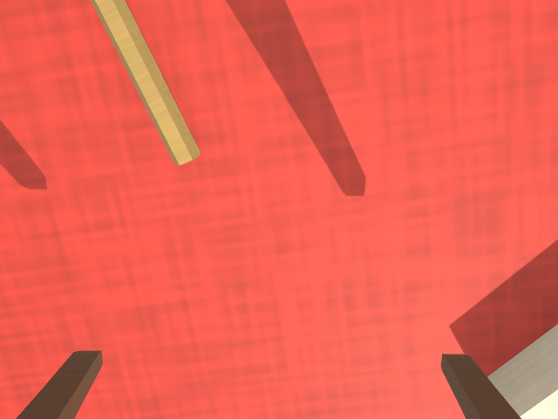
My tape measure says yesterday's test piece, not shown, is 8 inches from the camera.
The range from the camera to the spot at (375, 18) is 4.7 inches.
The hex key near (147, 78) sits 4.6 inches from the camera.
